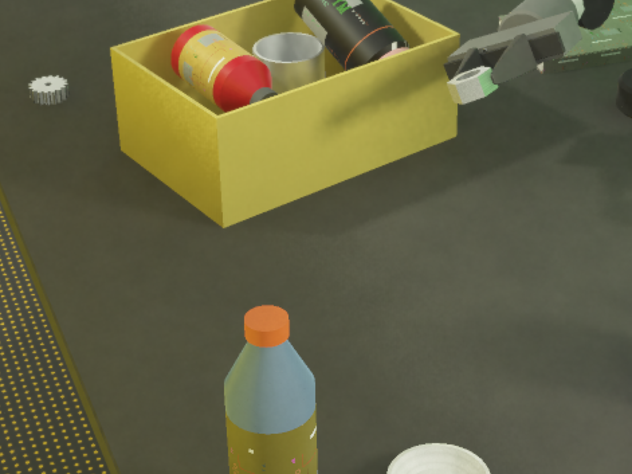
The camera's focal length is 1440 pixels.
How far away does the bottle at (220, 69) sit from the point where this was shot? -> around 1430 mm
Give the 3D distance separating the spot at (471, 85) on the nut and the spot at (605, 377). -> around 306 mm
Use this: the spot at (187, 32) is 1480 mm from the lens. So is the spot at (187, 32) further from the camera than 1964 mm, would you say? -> no
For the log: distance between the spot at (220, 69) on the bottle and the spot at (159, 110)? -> around 74 mm
